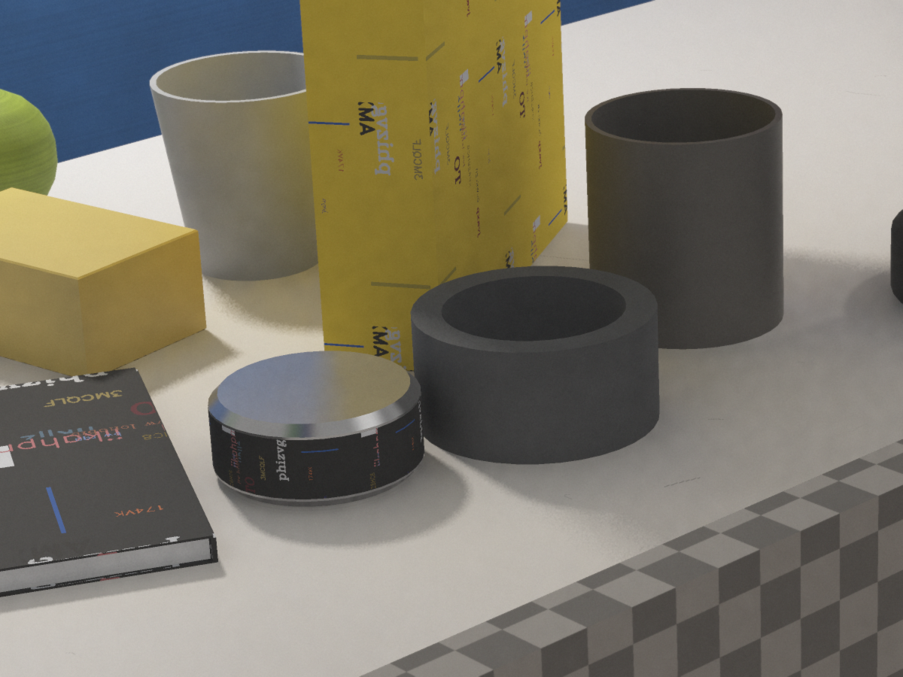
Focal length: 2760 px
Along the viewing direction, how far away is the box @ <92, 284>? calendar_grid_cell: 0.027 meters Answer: 1.198 meters
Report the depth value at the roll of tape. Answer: 1.087 meters
